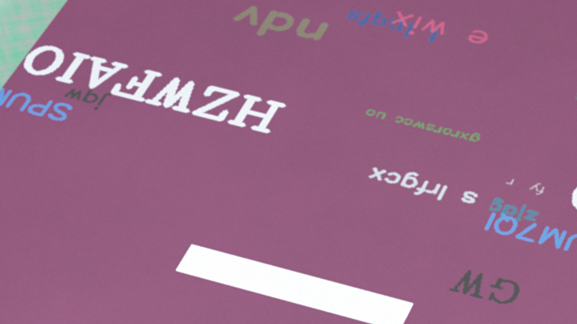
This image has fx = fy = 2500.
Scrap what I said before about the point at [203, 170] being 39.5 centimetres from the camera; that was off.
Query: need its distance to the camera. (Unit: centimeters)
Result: 52.9 centimetres
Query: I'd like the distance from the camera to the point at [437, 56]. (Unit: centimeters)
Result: 55.7 centimetres
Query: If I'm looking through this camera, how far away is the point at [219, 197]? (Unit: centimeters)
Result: 52.2 centimetres
